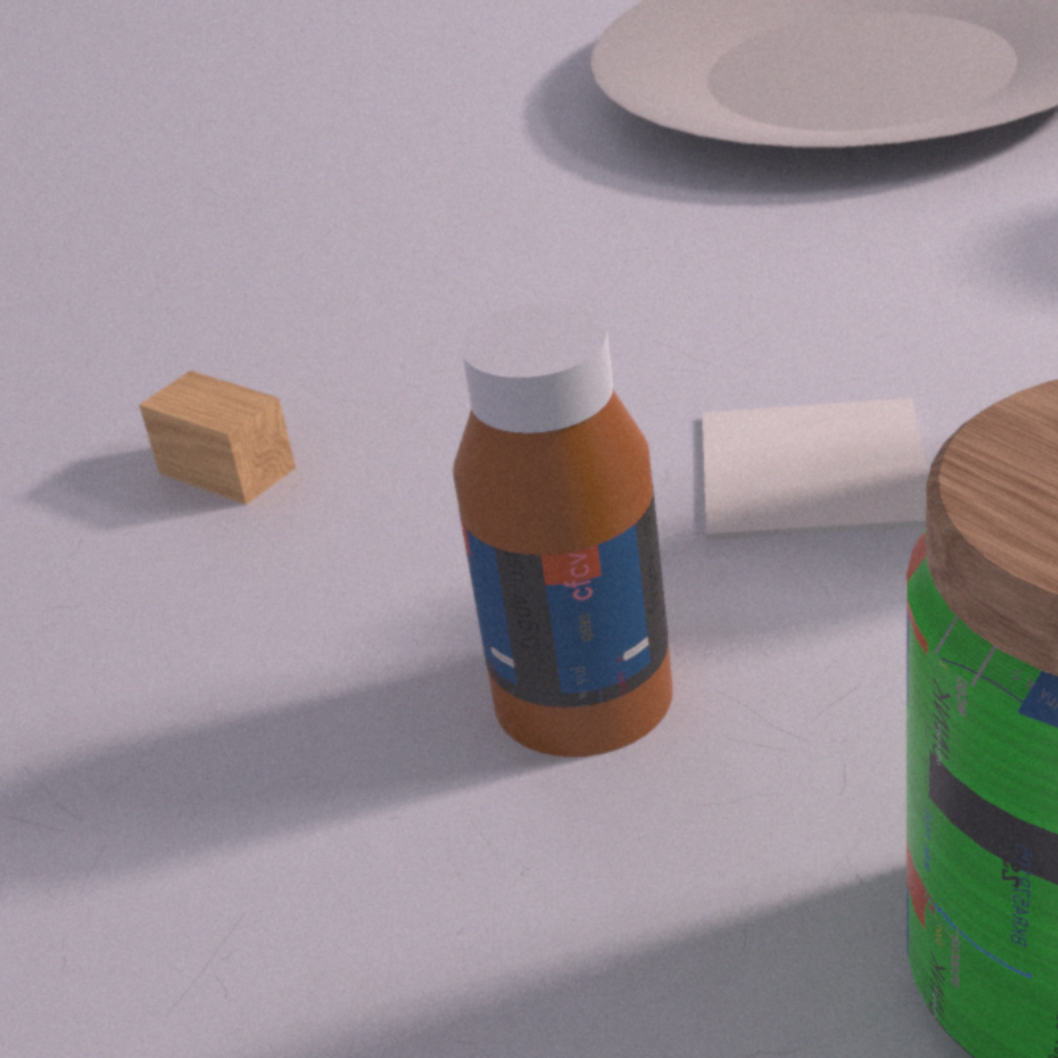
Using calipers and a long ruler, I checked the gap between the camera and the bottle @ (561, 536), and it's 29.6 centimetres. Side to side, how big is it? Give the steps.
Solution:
Depth ≈ 29.6 cm (from the question)
Edges: (466, 545), (655, 514)
Size in pixels = √((655 − 466)² + (545 − 514)²) = 192 px
Focal length ≈ 1780 px
Actual size = depth × size in pixels / focal length = 29.6 × 192 / 1780 = 3.2 cm
